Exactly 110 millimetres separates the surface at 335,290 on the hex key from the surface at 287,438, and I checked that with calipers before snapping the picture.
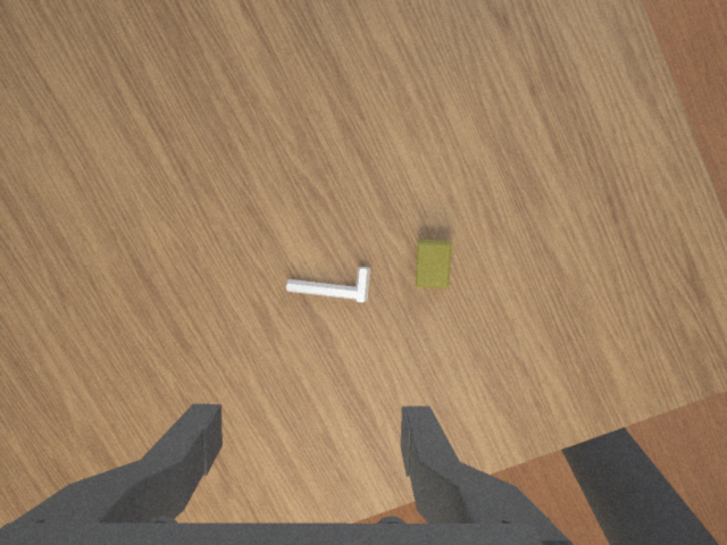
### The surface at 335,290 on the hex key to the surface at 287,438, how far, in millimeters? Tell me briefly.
It comes to 110 millimetres.

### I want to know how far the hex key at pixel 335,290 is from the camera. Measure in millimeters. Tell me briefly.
Depth: 265 millimetres.

